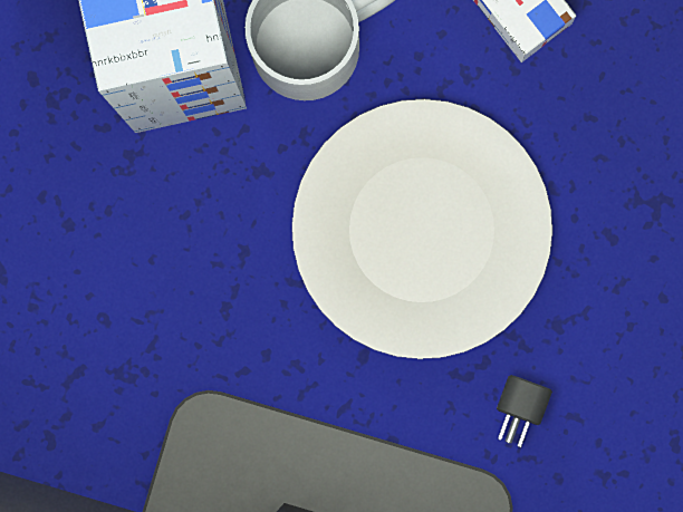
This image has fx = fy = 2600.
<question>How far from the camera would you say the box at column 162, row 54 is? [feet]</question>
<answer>The depth at the box at column 162, row 54 is 4.6 feet.</answer>
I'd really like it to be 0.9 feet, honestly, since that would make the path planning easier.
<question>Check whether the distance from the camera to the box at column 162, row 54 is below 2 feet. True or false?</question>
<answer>False.</answer>
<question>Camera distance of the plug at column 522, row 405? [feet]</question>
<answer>The plug at column 522, row 405 has a depth from the camera of 5.2 feet.</answer>
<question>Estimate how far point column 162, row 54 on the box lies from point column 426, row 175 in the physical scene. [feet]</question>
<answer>As the crow flies, point column 162, row 54 on the box to point column 426, row 175 is 0.9 feet.</answer>
